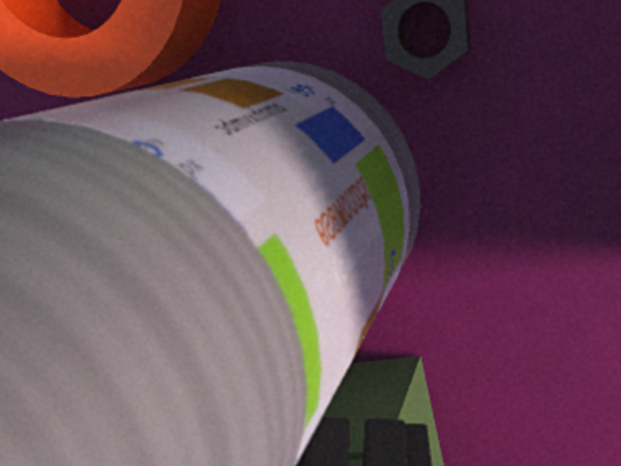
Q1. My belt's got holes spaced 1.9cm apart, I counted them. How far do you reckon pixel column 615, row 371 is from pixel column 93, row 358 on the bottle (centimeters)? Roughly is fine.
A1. approx. 13cm

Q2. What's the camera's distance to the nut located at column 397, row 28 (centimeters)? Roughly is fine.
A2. approx. 15cm

